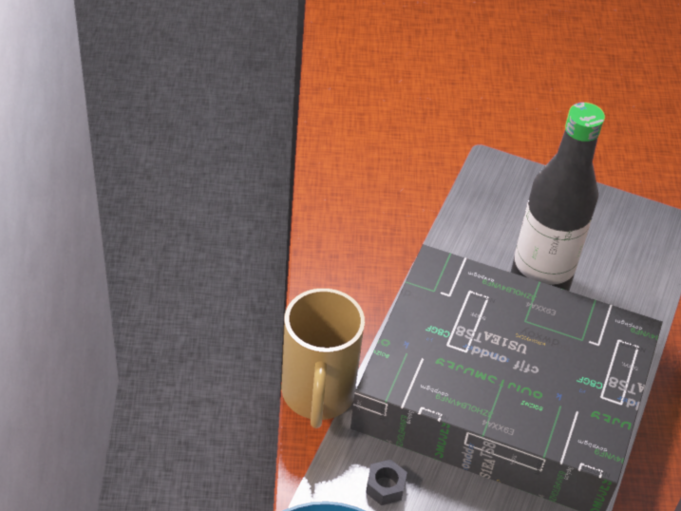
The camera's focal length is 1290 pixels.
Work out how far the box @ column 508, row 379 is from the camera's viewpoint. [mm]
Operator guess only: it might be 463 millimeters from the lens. approx. 1129 millimeters
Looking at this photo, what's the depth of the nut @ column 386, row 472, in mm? approx. 1120 millimeters
